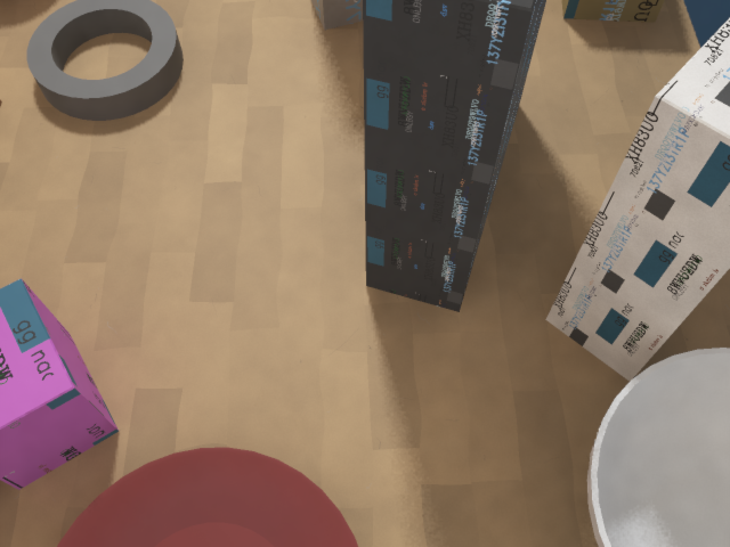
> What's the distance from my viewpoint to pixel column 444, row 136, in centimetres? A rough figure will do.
32 centimetres
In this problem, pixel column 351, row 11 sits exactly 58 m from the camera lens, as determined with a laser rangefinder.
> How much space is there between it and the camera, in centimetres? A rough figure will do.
Roughly 58 centimetres. The 58 m figure must have the wrong number or unit.
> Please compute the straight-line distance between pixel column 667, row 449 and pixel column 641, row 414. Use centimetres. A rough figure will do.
3 centimetres
